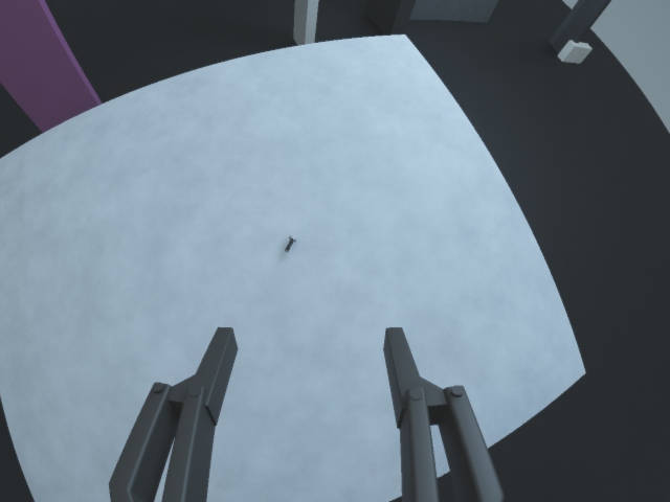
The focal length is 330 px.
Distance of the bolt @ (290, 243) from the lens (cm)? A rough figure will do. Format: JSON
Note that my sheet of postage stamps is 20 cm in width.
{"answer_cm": 43}
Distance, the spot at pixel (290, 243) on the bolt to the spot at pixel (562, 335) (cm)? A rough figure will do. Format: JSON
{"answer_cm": 46}
